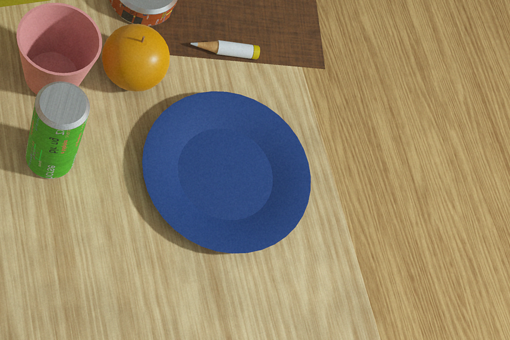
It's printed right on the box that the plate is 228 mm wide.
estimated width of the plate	228 mm
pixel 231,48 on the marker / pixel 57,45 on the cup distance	238 mm
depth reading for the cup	1069 mm
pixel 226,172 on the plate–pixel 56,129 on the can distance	273 mm
